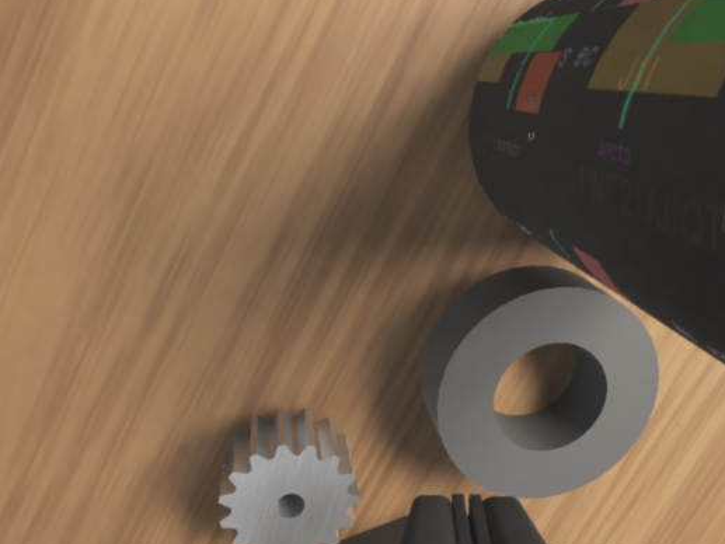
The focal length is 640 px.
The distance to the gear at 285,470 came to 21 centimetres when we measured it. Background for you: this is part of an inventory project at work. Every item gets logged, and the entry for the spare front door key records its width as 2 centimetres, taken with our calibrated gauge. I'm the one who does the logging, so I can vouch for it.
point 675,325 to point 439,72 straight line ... 12 centimetres
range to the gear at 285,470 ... 21 centimetres
